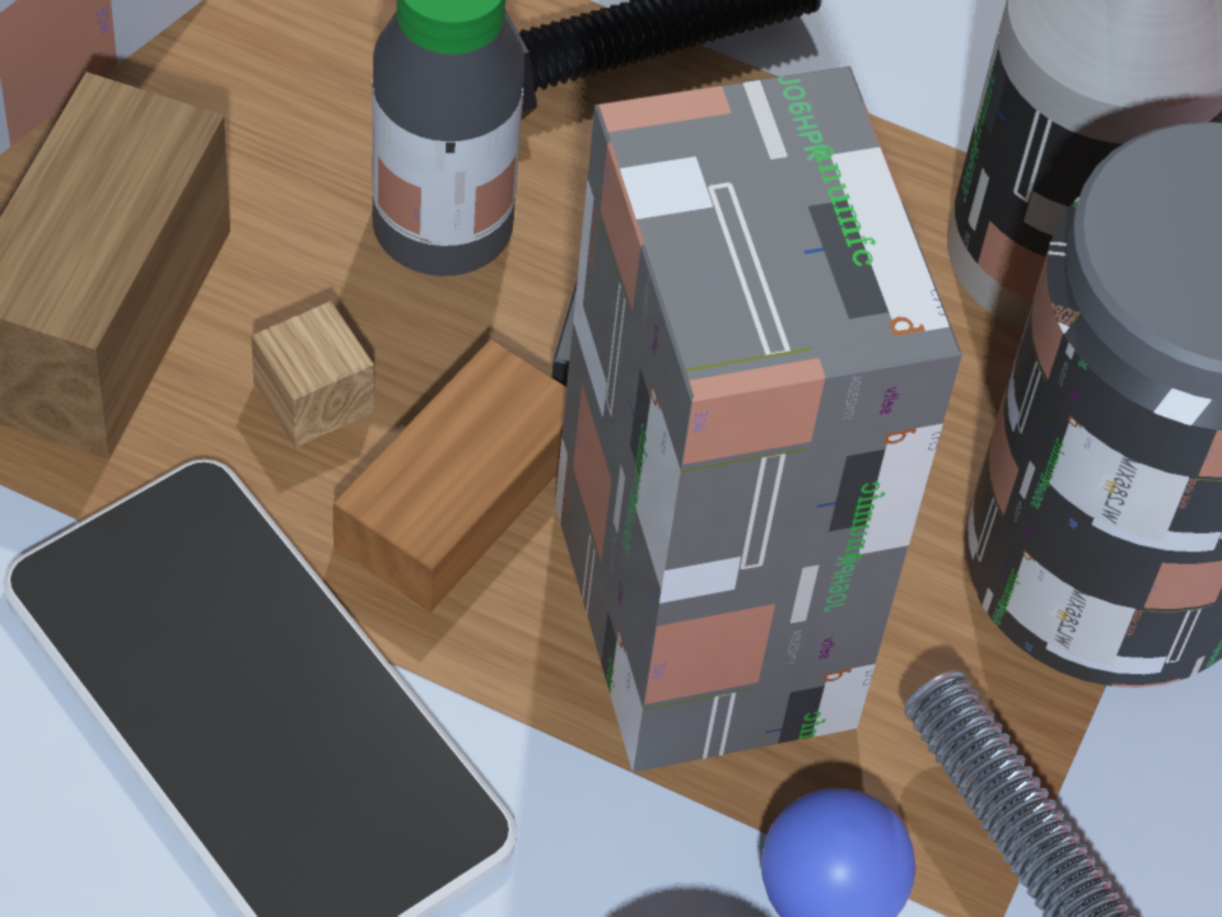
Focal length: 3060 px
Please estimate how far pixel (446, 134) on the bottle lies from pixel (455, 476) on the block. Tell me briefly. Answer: About 9.7 centimetres.
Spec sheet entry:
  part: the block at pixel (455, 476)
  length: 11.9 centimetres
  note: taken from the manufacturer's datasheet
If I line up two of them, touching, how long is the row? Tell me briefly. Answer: That comes to 23.8 centimetres.
